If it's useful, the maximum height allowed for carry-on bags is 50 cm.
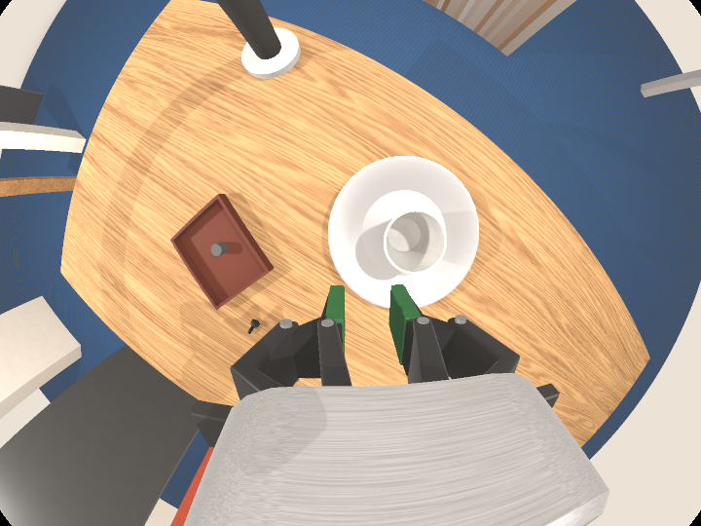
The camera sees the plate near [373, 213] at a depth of 36 cm.
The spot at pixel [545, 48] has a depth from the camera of 97 cm.
